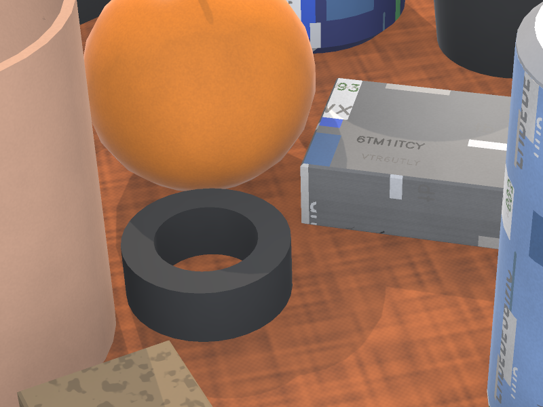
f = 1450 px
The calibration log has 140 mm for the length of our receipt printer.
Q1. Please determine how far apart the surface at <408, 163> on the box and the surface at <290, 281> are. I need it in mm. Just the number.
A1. 55

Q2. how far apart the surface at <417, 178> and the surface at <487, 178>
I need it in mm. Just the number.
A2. 22

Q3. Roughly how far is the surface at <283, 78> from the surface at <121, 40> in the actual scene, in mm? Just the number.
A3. 52

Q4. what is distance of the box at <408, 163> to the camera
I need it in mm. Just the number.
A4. 465

